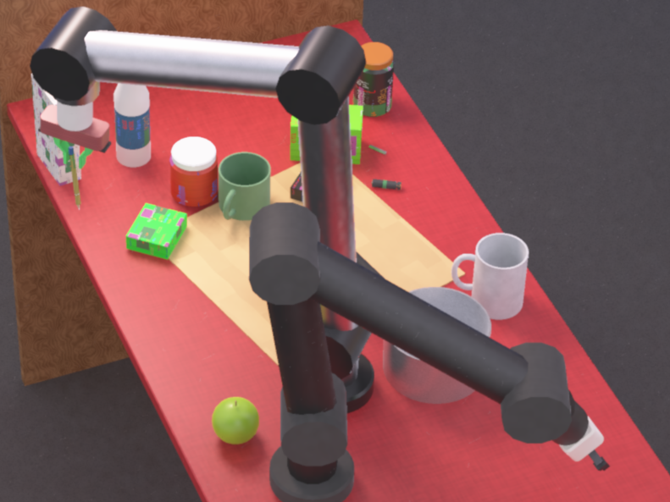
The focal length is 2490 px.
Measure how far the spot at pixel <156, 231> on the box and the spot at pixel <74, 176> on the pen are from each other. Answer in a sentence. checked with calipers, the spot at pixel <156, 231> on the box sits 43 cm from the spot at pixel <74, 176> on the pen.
A string stretched from the spot at pixel <156, 231> on the box to the spot at pixel <74, 176> on the pen would measure 43 cm.
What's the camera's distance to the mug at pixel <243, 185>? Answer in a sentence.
The depth of the mug at pixel <243, 185> is 539 cm.
